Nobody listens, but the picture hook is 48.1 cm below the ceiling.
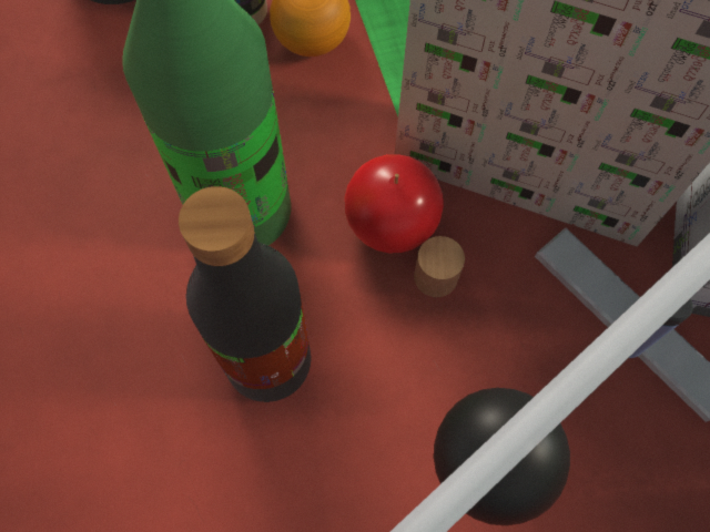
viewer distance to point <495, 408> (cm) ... 31.6
